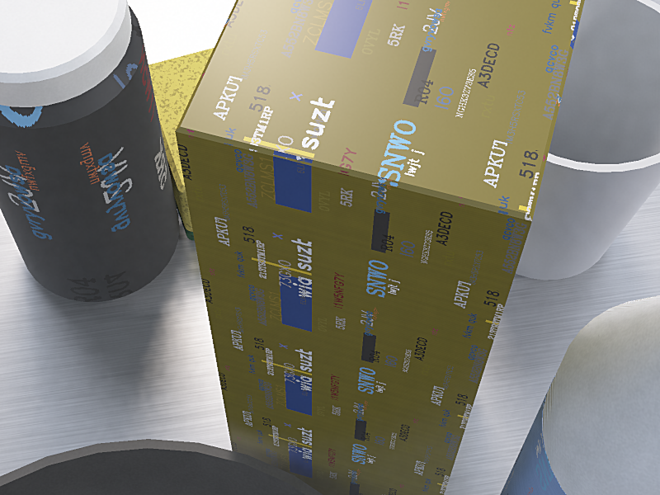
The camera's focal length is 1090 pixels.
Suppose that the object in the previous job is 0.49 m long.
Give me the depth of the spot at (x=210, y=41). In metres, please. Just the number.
0.494
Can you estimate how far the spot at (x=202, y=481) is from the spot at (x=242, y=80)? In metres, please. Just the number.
0.173
